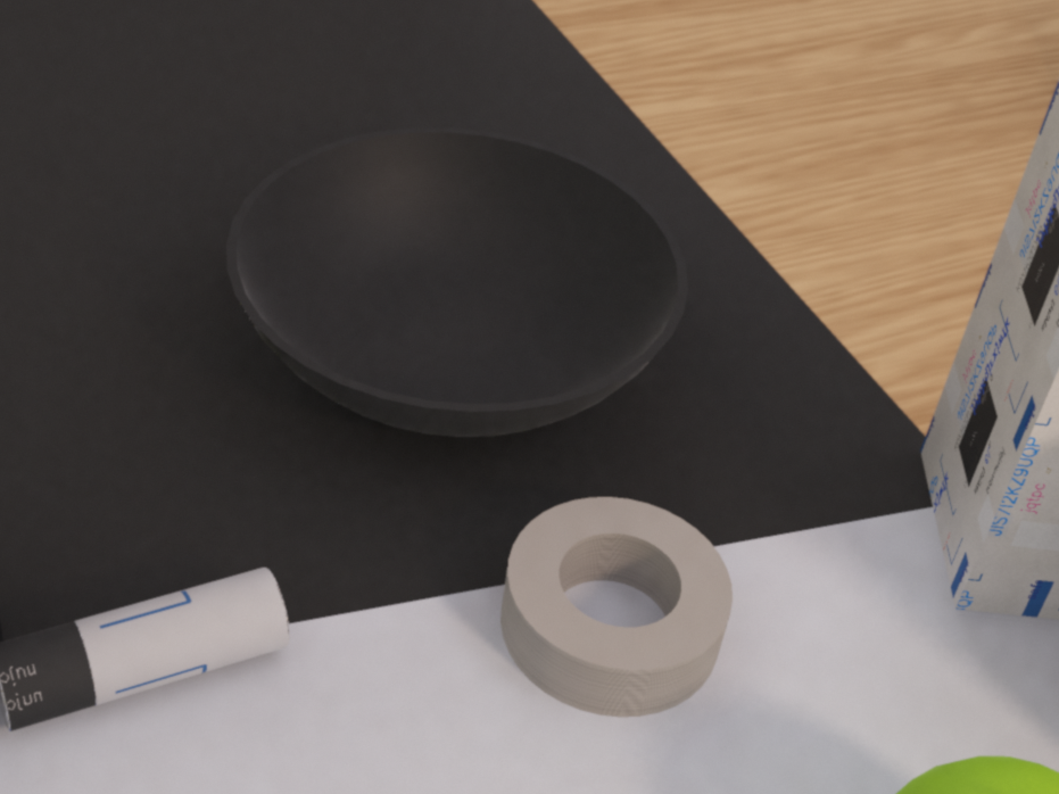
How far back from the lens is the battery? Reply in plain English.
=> 385 mm.
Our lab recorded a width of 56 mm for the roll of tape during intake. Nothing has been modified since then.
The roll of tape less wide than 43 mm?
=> No
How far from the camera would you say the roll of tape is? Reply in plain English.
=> 394 mm.
